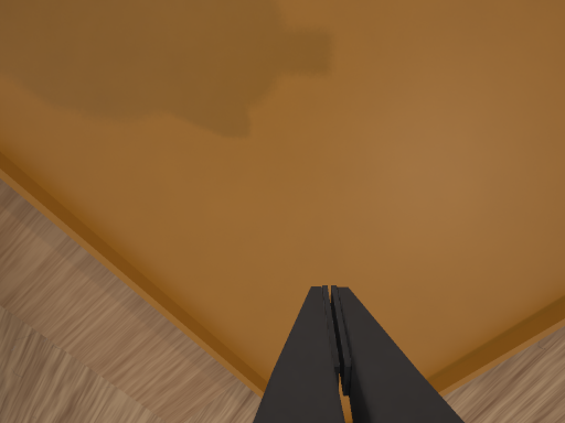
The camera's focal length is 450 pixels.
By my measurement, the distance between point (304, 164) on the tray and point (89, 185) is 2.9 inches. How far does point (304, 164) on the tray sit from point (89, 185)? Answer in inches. 2.9 inches
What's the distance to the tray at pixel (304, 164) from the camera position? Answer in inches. ~5.8 inches
